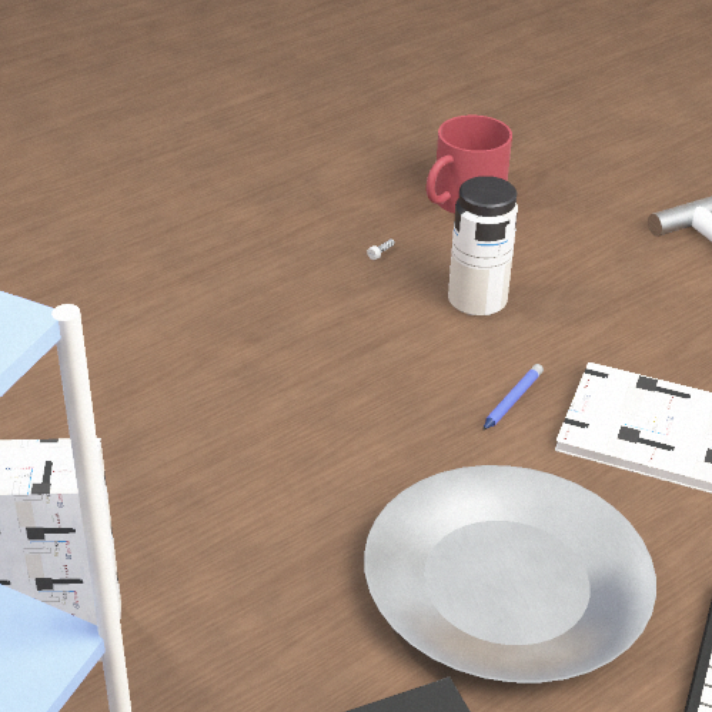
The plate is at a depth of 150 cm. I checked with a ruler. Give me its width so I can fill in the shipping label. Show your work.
Depth ≈ 150.0 cm (your figure)
Edges: (365, 573), (654, 573)
Apparent span = 654 - 365 = 289 px
Focal length ≈ 1370 px
Actual span = depth * apparent span / focal length = 150.0 * 289 / 1370 = 31.6 cm
